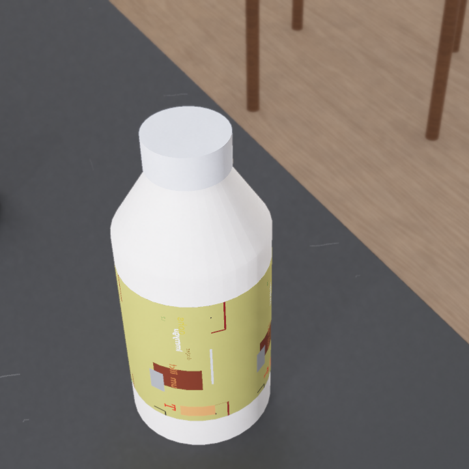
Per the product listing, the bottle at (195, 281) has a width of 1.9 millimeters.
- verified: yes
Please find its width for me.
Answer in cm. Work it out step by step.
1.9 millimeters can't be right, so I'll go by the picture.
Distance ~ 30.9 cm
Endpoints: (116, 275), (271, 275)
Size in the image = 271 - 116 = 155 px
Focal length ~ 870 px
Physical size = distance * size in the image / focal length = 30.9 * 155 / 870 = 5.5 cm
